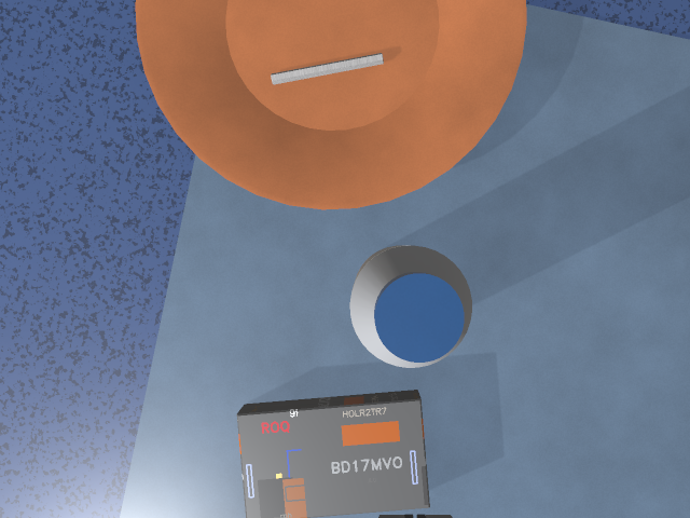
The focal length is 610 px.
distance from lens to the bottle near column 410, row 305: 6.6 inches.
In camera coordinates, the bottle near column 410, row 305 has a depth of 6.6 inches.
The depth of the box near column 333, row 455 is 10 inches.
